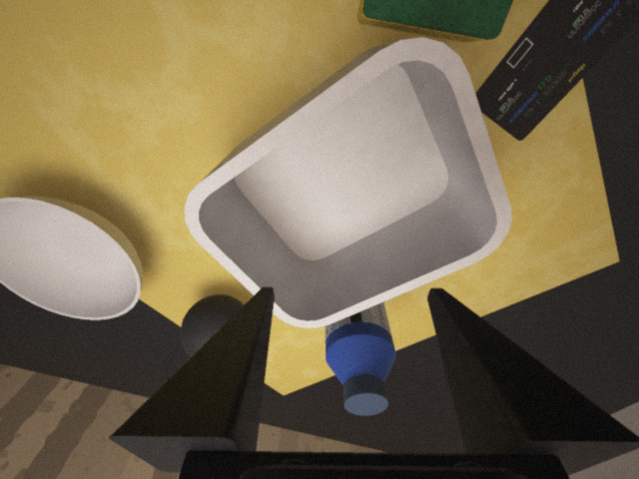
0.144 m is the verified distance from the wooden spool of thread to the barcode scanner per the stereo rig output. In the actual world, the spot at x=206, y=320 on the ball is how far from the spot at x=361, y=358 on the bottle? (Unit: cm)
roughly 14.2 cm

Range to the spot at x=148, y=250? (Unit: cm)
roughly 26.8 cm

